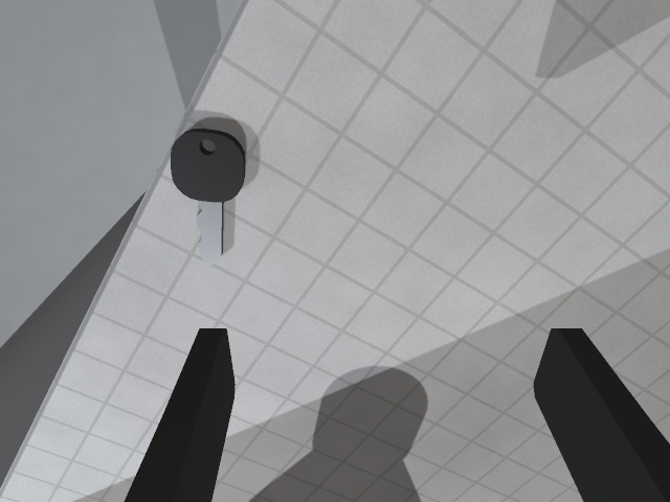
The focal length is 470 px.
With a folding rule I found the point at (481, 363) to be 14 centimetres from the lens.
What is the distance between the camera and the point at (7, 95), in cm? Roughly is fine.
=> 89
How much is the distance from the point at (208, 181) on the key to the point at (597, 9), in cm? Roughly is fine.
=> 9
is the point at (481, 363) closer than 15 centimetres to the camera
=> yes
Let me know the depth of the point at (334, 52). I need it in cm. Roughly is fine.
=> 10
